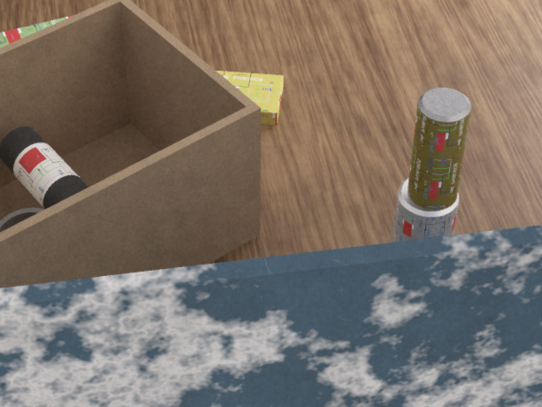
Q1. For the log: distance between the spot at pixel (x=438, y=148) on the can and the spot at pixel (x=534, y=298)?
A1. 21.2 centimetres

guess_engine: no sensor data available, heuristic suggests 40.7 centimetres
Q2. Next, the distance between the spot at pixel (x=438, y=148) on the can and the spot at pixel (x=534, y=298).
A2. 21.2 centimetres

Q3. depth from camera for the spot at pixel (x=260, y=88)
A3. 181.5 centimetres

